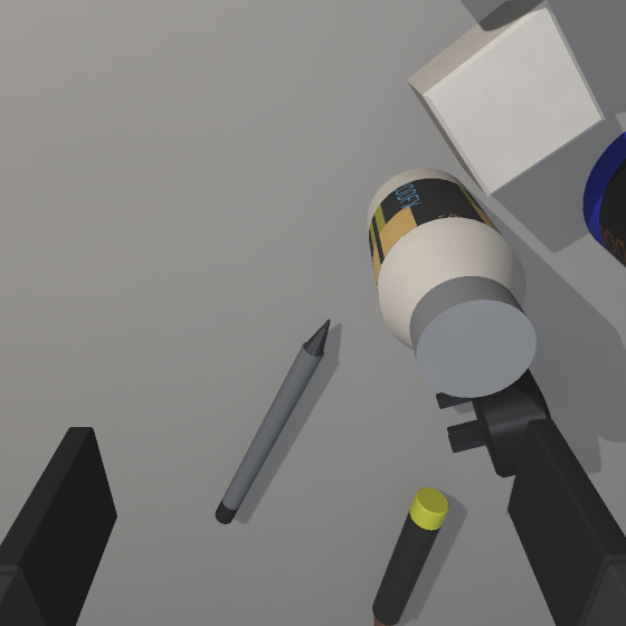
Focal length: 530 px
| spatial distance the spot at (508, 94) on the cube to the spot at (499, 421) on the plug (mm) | 127 |
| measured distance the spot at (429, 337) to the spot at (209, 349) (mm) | 143 |
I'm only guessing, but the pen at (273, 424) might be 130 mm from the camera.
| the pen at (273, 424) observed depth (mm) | 259 |
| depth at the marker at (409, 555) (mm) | 296 |
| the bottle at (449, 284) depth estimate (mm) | 136 |
